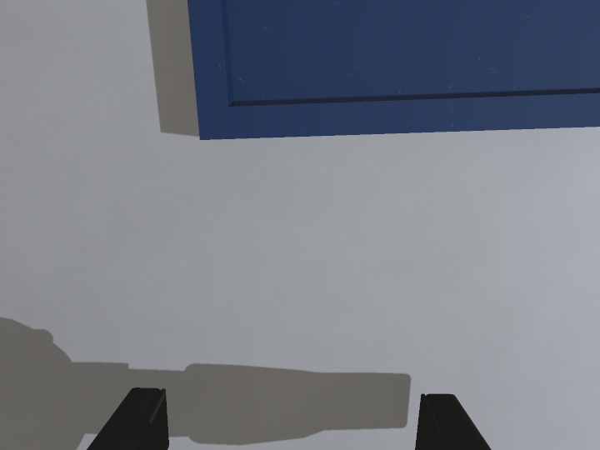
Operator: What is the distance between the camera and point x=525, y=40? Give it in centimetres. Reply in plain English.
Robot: Somewhere near 10.1 centimeters.
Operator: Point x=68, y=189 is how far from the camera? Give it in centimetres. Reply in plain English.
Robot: The camera is 11.6 centimeters from point x=68, y=189.
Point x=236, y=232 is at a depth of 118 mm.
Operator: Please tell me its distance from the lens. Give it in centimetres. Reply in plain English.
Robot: 11.8 centimeters, as you mentioned.
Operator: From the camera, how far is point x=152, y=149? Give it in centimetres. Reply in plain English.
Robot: Depth: 11.3 centimeters.
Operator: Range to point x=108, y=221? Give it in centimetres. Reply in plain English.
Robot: The camera is 11.8 centimeters from point x=108, y=221.
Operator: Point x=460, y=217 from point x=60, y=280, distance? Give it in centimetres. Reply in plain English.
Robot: 11.3 centimeters
